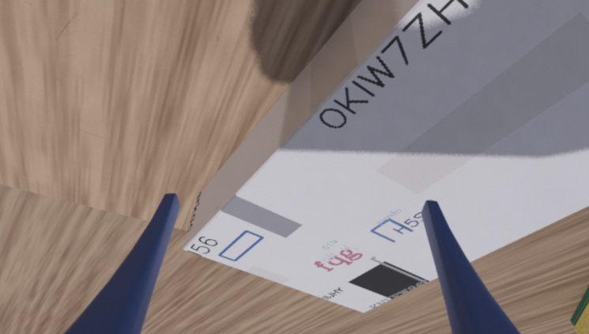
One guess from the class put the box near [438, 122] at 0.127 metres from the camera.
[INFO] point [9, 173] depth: 0.233 metres
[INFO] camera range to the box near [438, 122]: 0.14 metres
